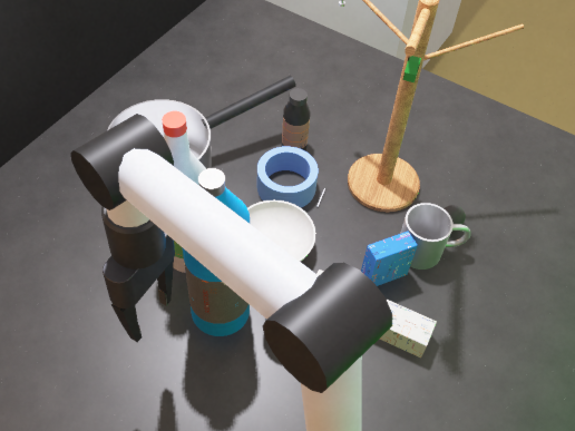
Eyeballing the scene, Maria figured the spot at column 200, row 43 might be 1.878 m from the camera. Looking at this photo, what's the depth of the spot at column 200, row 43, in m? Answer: I'd estimate 1.383 m.
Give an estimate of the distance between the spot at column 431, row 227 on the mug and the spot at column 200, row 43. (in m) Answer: That's roughly 0.628 m.
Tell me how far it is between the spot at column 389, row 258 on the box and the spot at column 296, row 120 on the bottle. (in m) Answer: Straight line: 0.299 m.
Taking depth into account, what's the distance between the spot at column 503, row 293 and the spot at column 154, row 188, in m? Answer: About 0.698 m apart.
